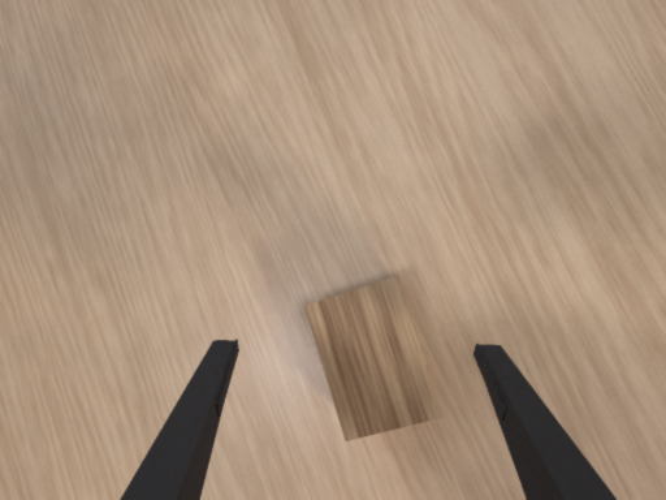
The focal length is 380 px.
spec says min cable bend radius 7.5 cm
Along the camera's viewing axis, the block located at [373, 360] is 14.3 cm out.
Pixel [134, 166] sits 19.3 cm from the camera.
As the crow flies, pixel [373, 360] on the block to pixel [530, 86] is 12.7 cm.
